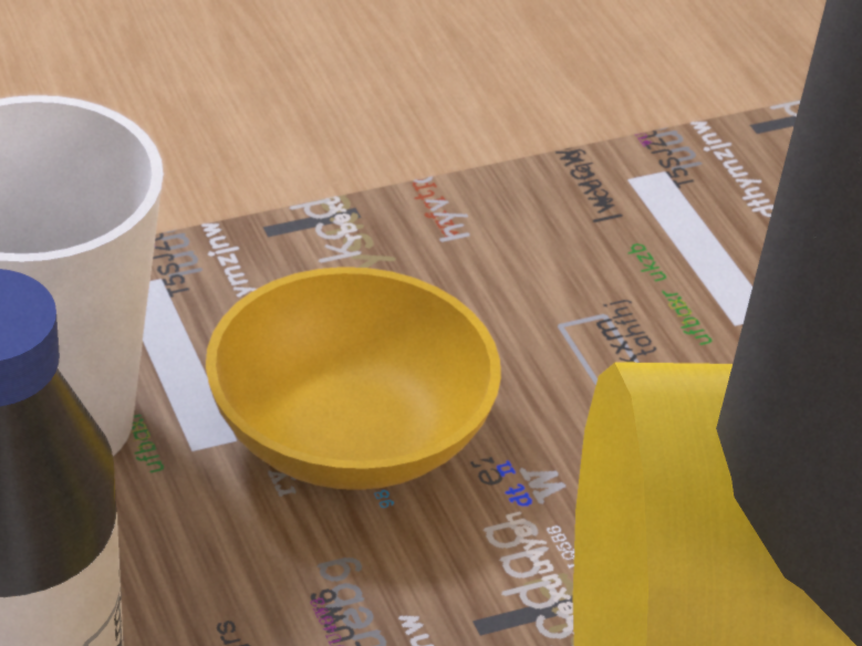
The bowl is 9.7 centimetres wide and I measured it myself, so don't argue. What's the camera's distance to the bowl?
roughly 76.6 centimetres
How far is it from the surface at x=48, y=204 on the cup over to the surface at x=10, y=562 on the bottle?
roughly 21.1 centimetres
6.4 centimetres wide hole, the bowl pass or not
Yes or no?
no
